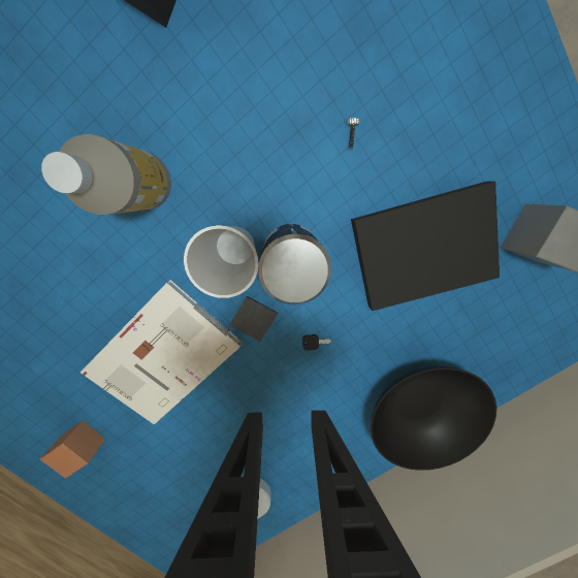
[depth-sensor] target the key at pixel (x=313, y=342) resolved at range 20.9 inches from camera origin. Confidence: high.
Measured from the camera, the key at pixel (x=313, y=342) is 20.9 inches away.
